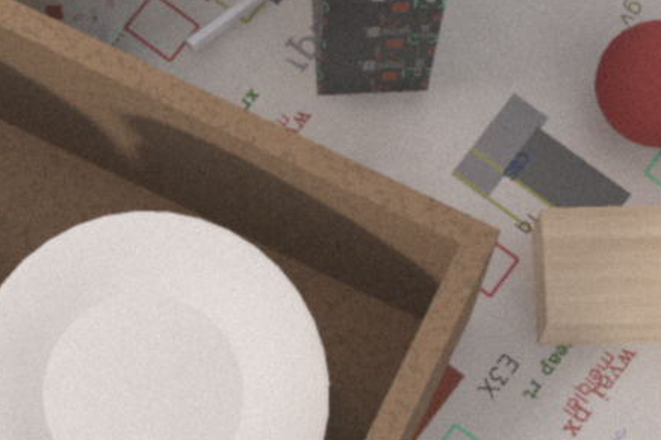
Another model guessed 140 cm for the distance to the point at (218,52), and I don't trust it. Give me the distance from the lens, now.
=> 142 cm.
